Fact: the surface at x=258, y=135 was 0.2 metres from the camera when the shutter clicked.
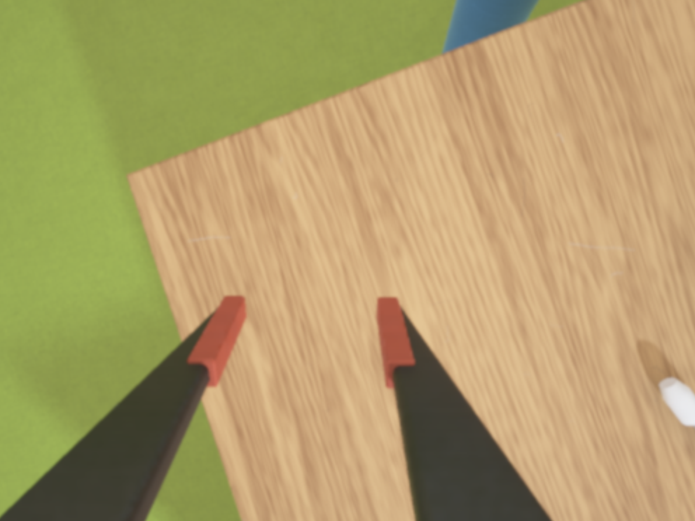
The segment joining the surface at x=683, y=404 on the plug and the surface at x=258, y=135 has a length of 0.209 metres.
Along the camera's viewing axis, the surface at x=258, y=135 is 0.2 metres out.
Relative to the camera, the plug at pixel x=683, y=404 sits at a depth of 0.177 metres.
